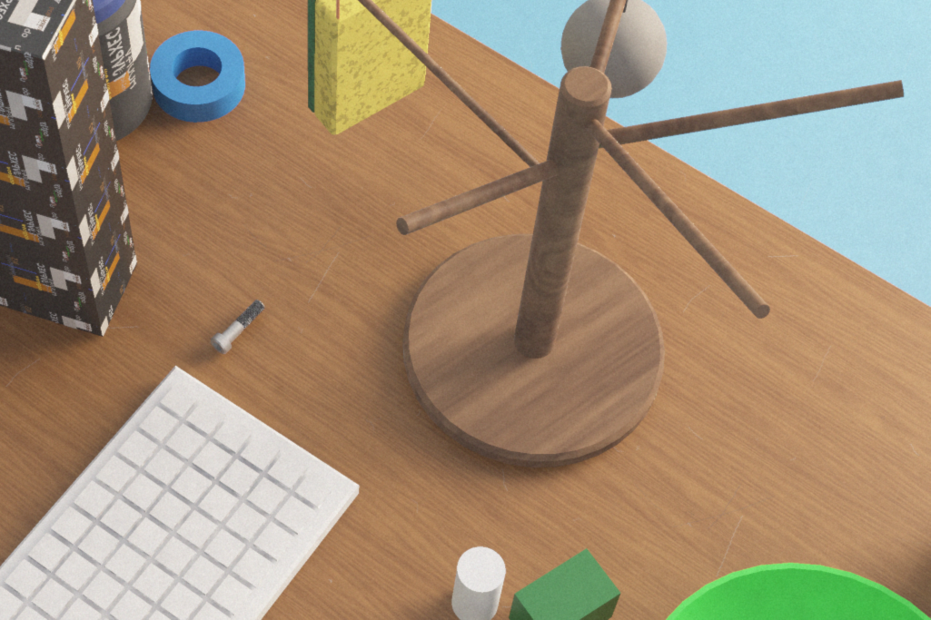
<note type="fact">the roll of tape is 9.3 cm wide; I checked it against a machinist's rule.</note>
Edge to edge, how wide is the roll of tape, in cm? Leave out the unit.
9.3

